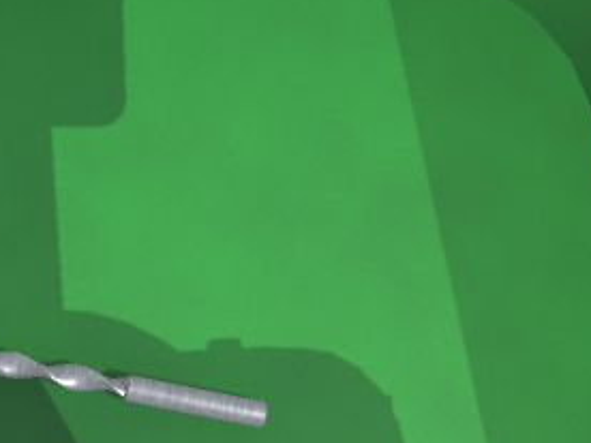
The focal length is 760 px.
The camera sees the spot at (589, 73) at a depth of 19 centimeters.
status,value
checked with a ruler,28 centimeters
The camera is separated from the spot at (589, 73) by 28 centimeters.
